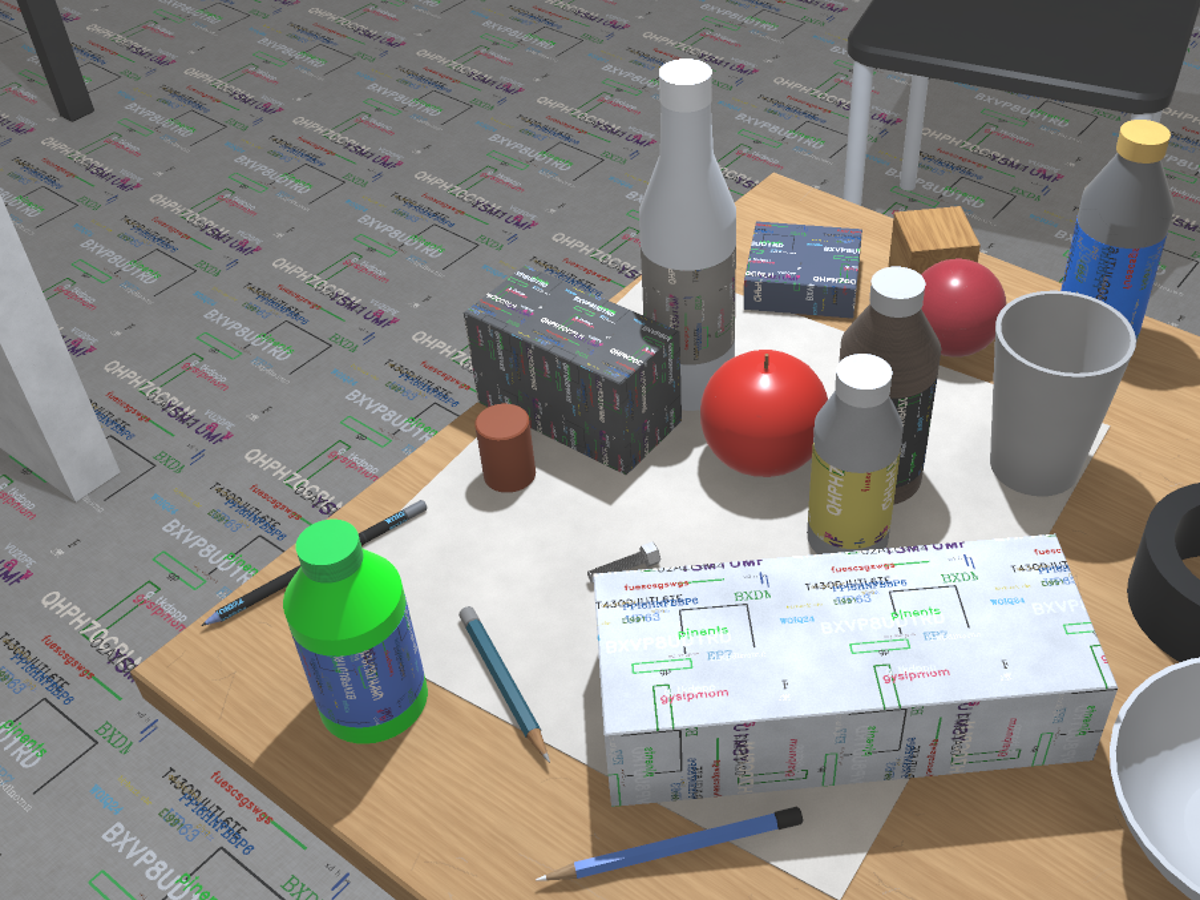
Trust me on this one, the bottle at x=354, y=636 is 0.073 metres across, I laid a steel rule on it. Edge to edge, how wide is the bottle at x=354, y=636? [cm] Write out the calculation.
Real span ≈ 7.3 cm (from the question)
So the width is 7.3 cm.
